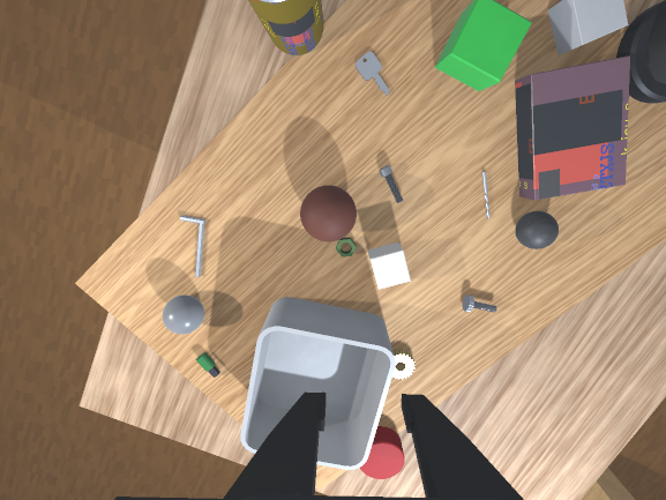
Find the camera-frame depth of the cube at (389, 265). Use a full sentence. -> The depth at the cube at (389, 265) is 36.6 cm.
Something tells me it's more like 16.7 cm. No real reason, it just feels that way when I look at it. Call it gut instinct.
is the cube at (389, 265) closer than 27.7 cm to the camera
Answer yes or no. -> No
